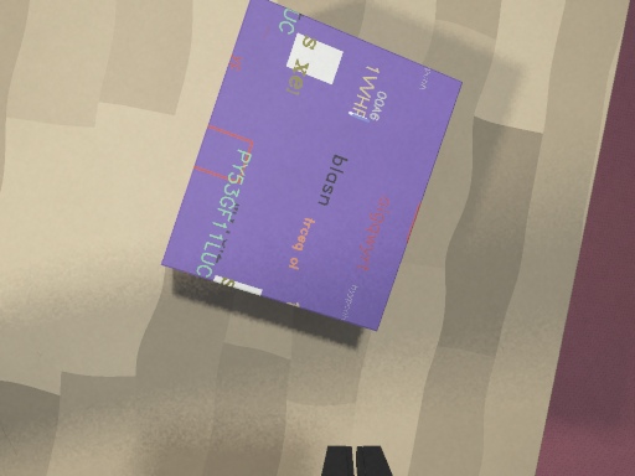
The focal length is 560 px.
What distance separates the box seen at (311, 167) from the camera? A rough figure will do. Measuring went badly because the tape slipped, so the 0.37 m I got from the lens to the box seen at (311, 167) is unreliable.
0.27 m.

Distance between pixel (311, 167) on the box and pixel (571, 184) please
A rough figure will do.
0.21 m.

